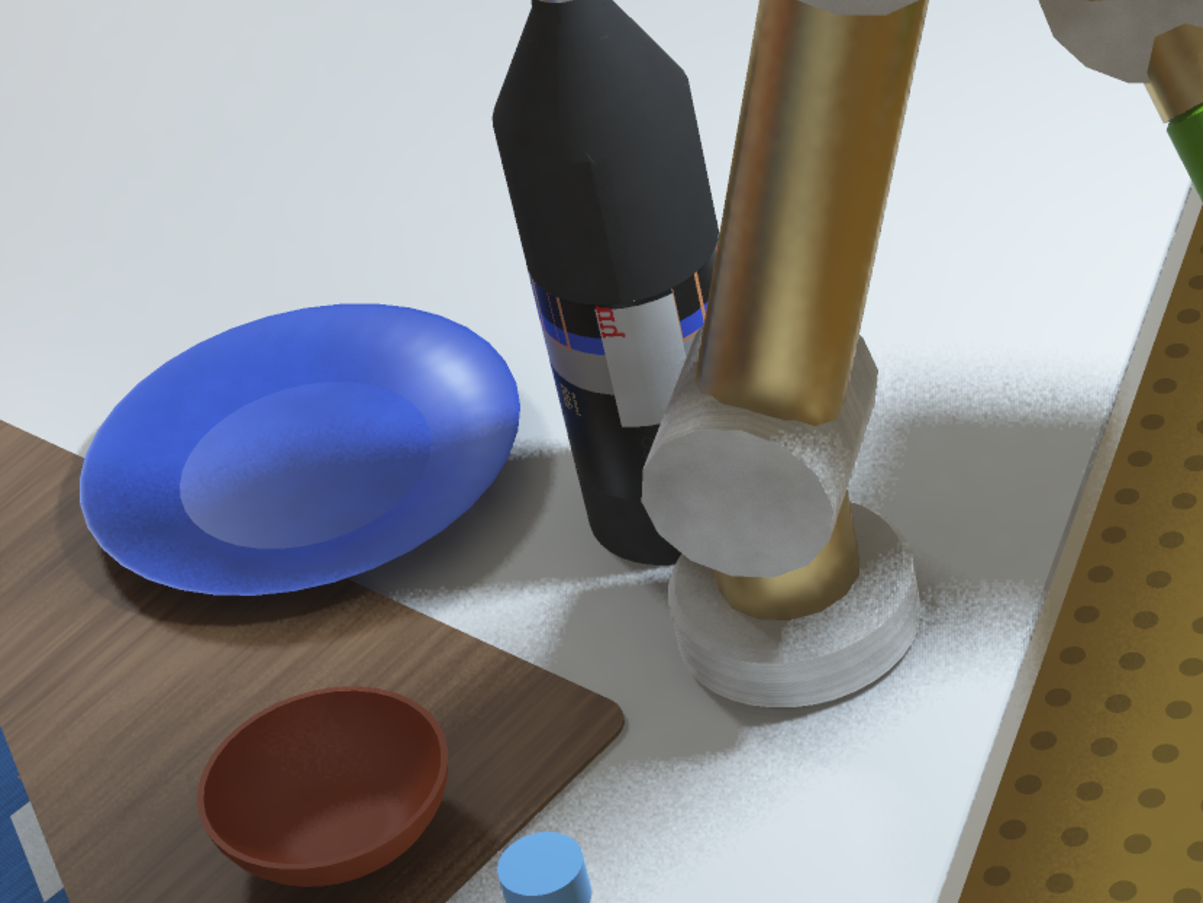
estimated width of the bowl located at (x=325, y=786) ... 0.4 feet
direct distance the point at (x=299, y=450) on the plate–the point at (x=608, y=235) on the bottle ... 0.9 feet
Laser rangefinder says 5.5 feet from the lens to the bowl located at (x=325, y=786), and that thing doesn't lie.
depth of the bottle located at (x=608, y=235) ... 5.4 feet
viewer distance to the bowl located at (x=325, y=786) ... 5.5 feet
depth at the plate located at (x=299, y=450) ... 6.1 feet
